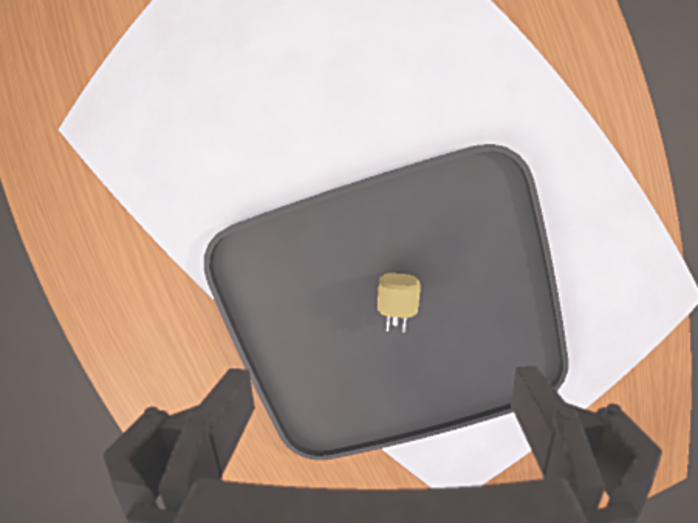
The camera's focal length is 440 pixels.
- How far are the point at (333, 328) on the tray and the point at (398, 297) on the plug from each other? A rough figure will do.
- 8 centimetres.
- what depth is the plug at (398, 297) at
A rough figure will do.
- 32 centimetres.
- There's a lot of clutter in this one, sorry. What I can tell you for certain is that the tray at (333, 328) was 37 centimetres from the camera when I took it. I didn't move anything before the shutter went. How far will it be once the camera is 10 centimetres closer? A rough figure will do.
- 27 centimetres.
